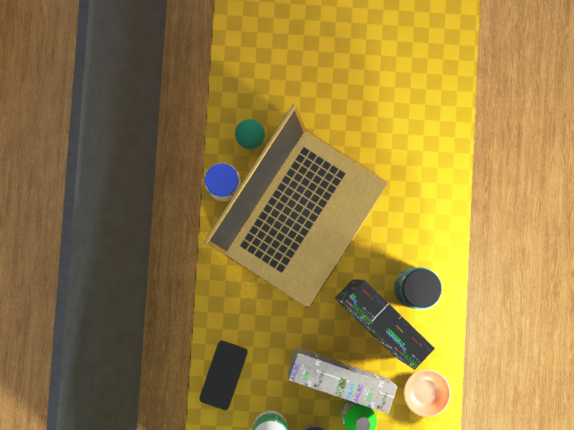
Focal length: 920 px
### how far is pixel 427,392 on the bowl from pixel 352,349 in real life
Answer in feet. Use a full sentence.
The vector from pixel 427,392 on the bowl to pixel 352,349 has a length of 0.6ft.

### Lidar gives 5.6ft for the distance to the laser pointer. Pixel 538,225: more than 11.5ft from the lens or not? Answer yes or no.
No.

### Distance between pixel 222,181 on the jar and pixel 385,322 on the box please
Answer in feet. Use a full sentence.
The direct distance between pixel 222,181 on the jar and pixel 385,322 on the box works out to 1.5ft.

